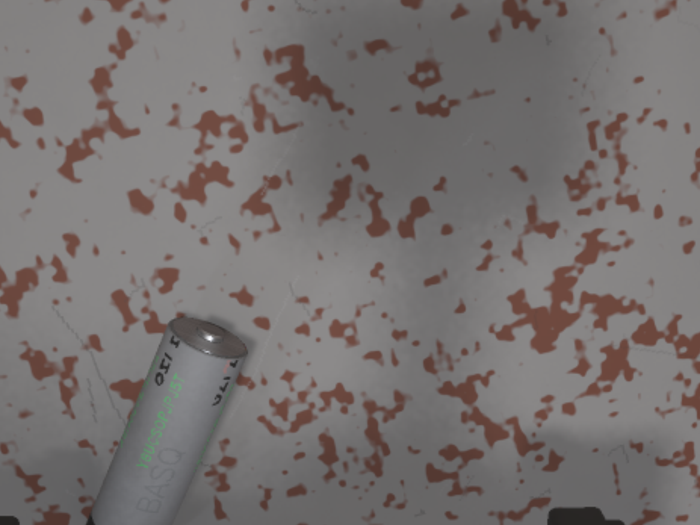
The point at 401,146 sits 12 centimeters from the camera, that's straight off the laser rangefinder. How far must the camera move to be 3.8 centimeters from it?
8.2 centimeters.

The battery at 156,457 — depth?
11.6 centimeters.

